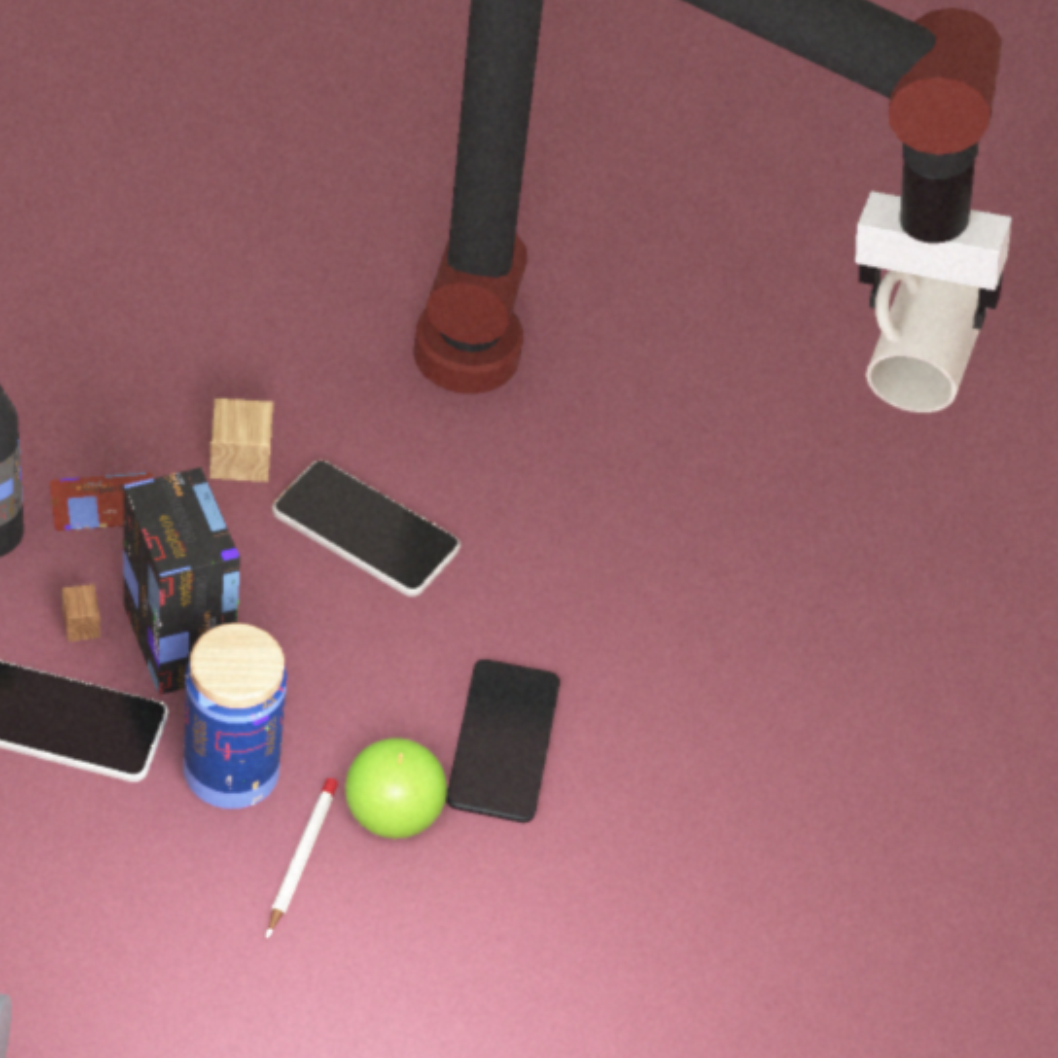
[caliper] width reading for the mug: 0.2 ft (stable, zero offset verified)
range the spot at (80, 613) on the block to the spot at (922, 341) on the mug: 2 ft
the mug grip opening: 0.2 ft
